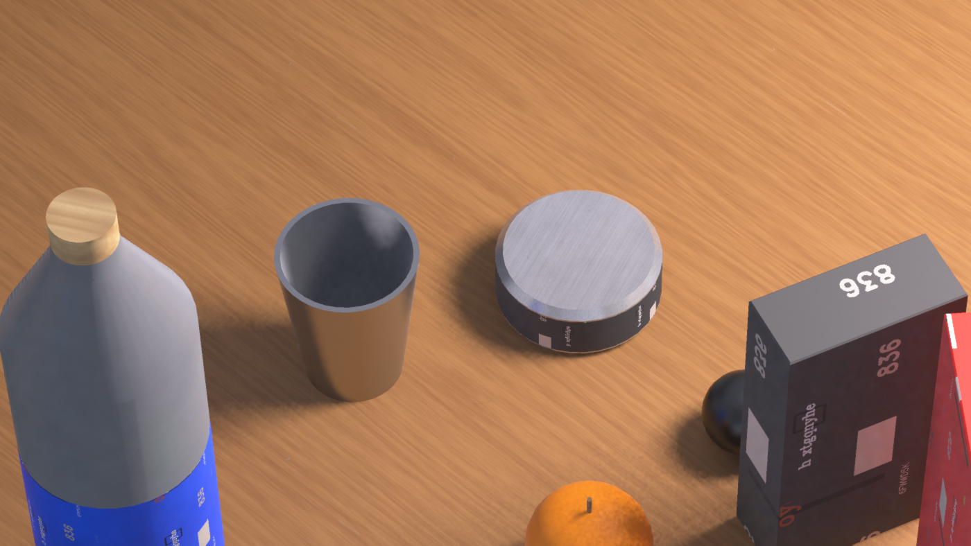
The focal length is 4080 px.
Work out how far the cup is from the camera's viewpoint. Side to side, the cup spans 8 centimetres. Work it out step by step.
Actual span ~ 8.0 cm (your figure)
Opposite edges: (281, 289), (411, 309)
Span in pixels = sqrt((411 - 281)**2 + (309 - 289)**2) = 132 px
Depth = focal length * actual span / span in pixels = 4080 * 8.0 / 132 = 247.3 cm
